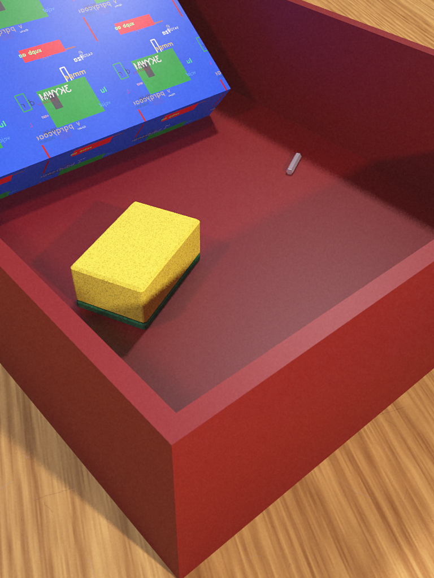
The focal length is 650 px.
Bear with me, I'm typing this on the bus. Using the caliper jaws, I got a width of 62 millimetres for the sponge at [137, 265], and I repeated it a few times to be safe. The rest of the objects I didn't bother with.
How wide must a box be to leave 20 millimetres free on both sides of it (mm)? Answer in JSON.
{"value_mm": 102}
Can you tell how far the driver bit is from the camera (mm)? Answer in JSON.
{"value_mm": 568}
